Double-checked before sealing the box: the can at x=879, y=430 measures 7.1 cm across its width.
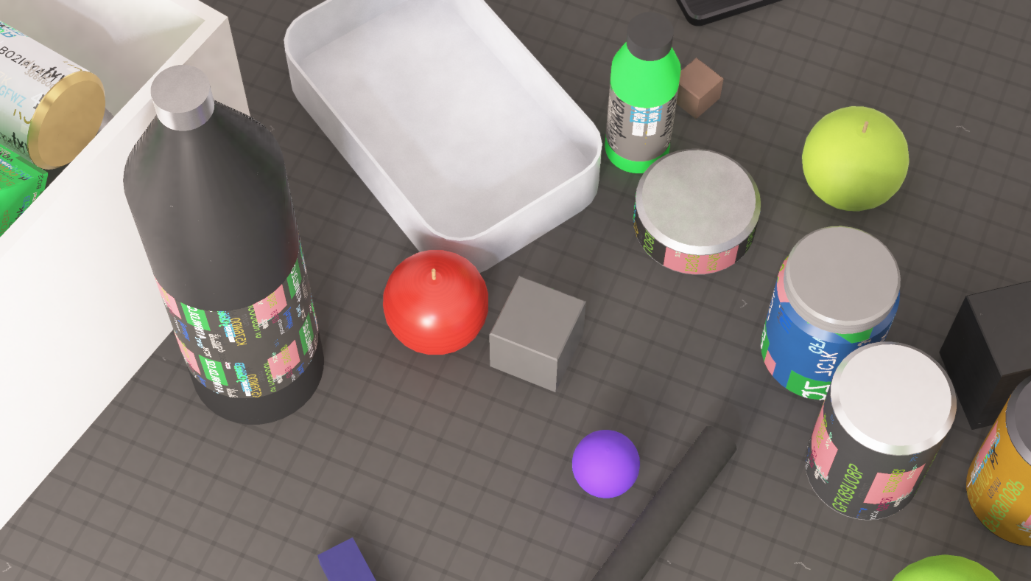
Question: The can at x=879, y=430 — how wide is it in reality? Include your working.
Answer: Actual size ≈ 7.1 cm, as given
No estimate is needed, so the answer is 7.1 cm.
